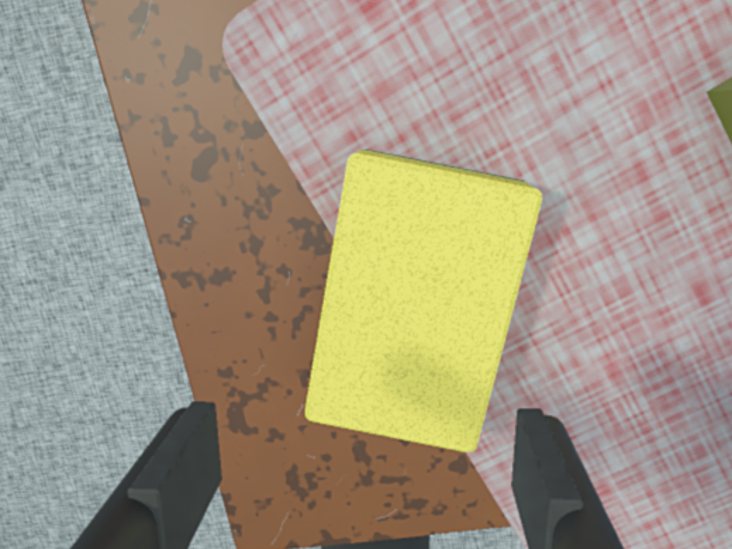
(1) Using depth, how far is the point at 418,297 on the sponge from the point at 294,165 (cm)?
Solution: 7.9 cm
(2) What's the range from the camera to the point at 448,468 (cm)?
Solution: 27.6 cm
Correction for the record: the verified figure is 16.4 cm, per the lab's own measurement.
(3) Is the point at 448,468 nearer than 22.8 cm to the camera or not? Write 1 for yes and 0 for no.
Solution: 1
